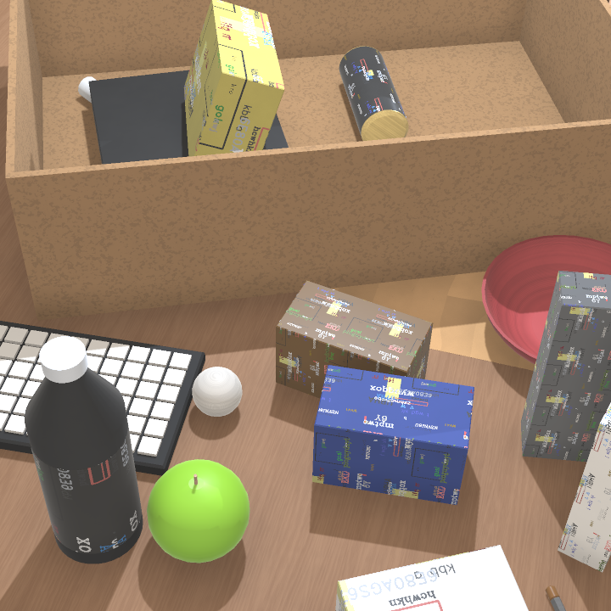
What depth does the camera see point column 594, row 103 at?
1.17 m.

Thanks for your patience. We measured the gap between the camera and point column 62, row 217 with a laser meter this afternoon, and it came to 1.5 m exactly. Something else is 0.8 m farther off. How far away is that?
2.3 m.

